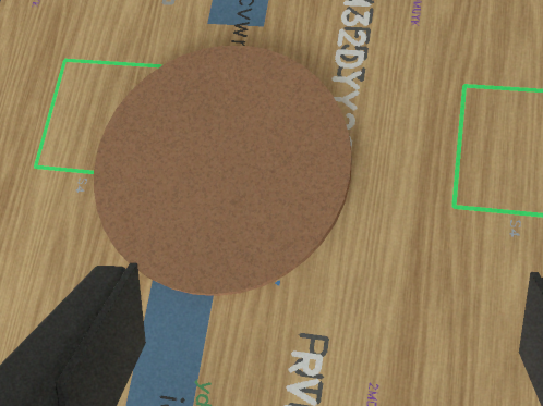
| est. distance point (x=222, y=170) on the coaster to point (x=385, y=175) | 61 mm |
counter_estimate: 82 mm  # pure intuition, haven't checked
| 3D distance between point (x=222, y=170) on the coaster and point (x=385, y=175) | 61 mm |
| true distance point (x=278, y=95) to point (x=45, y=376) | 183 mm |
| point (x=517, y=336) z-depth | 217 mm |
